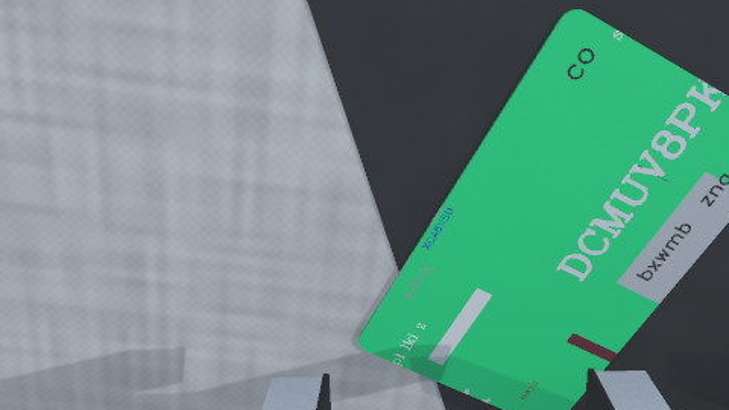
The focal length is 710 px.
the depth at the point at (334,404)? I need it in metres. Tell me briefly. The depth of the point at (334,404) is 0.171 meters.
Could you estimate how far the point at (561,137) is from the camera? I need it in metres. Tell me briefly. The distance between the lens and the point at (561,137) is 0.137 meters.
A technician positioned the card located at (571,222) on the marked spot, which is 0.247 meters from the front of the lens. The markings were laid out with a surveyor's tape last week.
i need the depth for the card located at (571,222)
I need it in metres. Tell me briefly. The distance between the lens and the card located at (571,222) is 0.247 meters.
